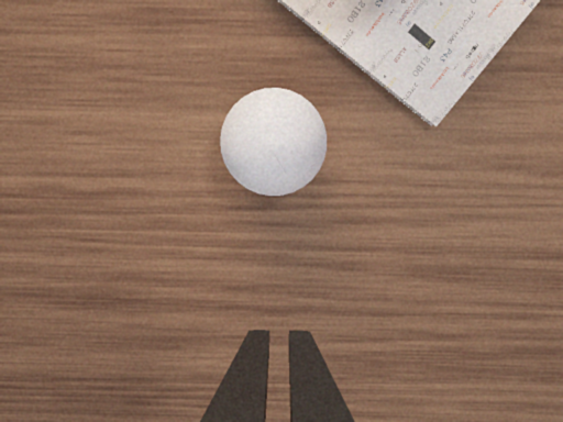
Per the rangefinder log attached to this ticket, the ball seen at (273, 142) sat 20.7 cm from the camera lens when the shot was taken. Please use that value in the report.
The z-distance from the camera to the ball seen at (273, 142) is 20.7 cm.
